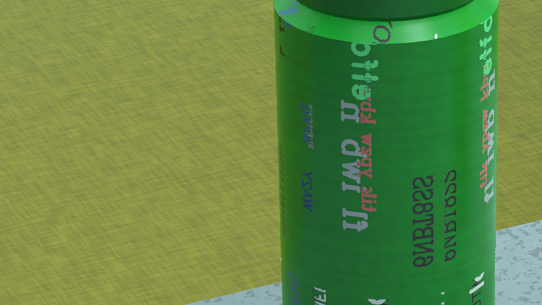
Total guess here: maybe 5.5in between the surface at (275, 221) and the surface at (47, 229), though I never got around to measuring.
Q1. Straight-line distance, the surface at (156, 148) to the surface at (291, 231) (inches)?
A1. ~70.7in.

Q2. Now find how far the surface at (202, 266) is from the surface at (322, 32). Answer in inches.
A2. ~63.2in.

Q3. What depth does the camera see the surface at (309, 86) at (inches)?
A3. ~29.7in.

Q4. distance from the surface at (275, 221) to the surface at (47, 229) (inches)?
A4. ~8.6in.

